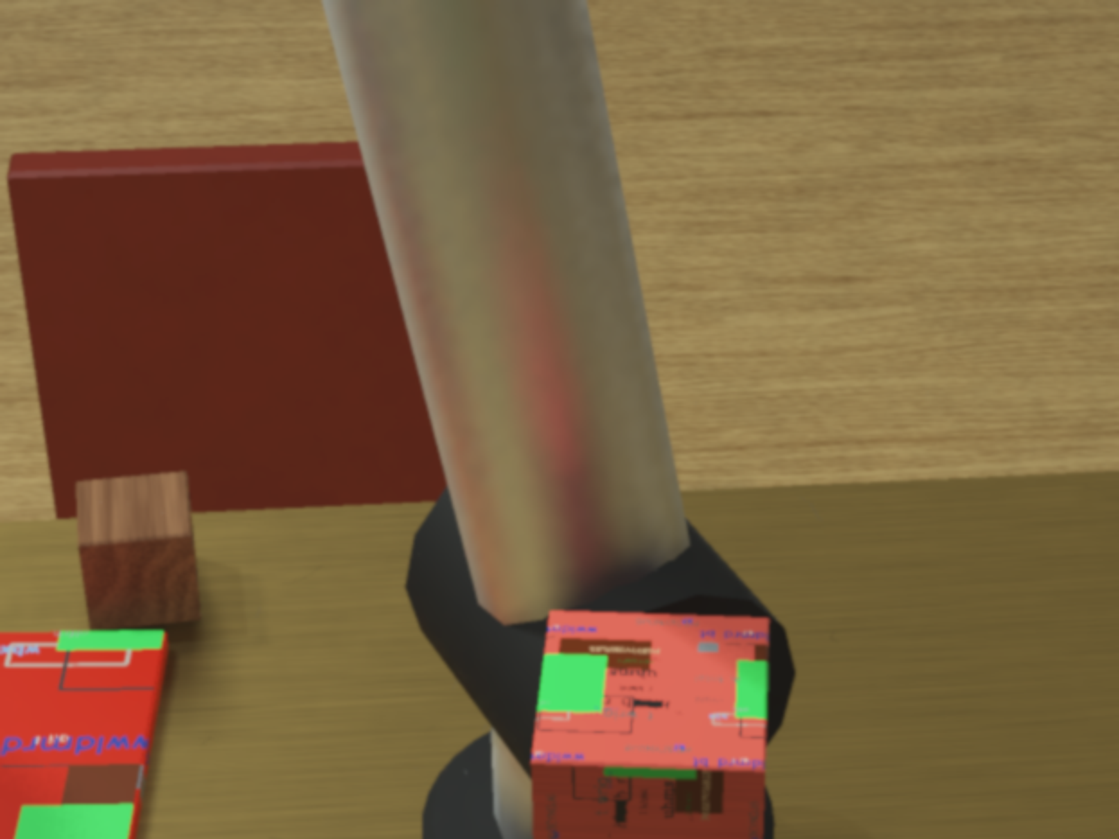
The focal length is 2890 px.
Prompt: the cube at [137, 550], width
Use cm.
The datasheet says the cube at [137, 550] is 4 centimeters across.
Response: 4 cm.

